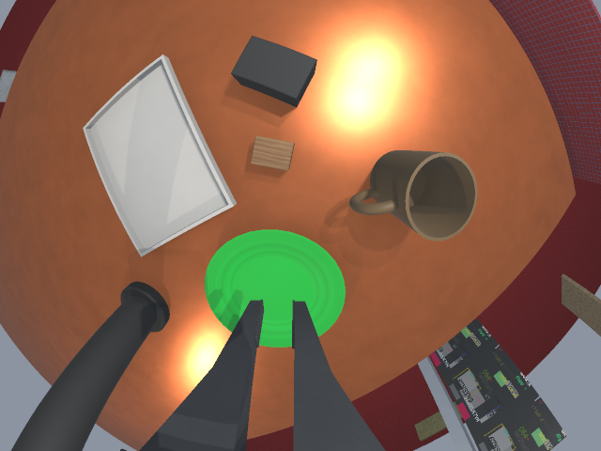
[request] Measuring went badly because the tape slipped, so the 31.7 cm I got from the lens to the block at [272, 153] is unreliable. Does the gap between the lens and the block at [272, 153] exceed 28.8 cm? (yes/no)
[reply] No
